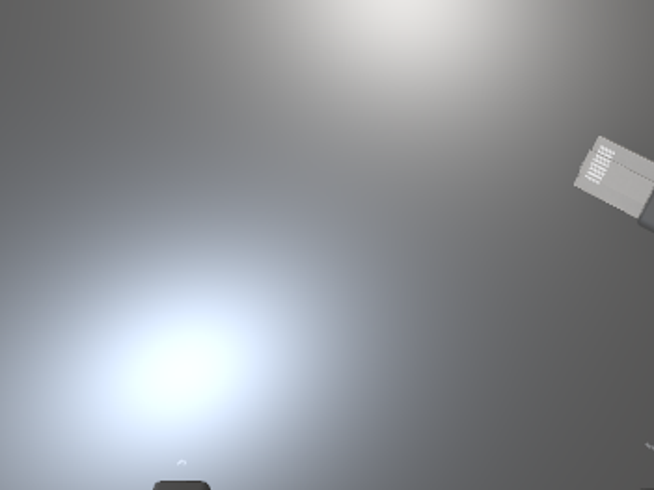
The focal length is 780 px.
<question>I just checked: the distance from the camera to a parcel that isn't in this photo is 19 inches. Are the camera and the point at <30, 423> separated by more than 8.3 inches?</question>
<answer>yes</answer>
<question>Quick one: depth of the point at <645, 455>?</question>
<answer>approx. 6.6 inches</answer>
